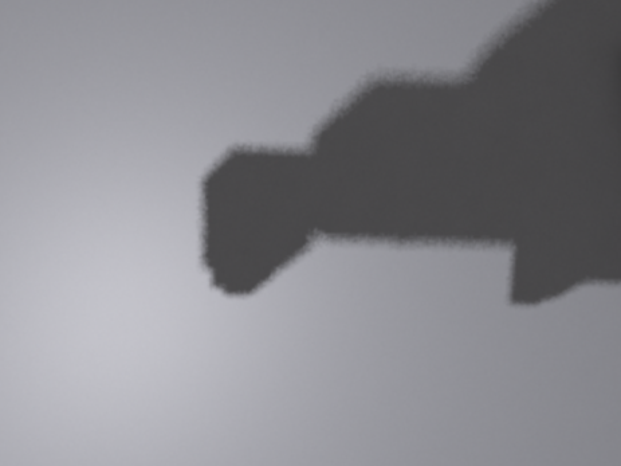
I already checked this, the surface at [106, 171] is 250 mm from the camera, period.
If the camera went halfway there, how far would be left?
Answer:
Going by the figure you gave, it's 125 mm.
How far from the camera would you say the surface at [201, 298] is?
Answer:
That's 258 mm.
